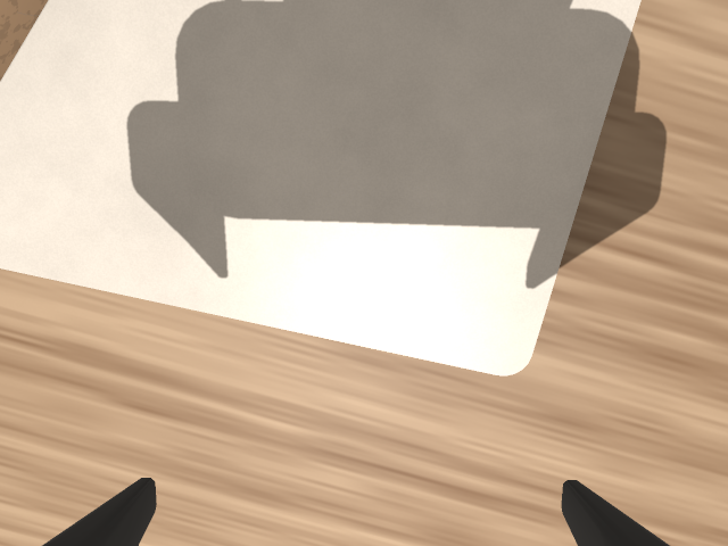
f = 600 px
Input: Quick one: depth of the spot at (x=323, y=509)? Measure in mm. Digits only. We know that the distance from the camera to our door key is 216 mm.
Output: 253
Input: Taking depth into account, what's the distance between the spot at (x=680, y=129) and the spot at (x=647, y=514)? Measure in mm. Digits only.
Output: 155
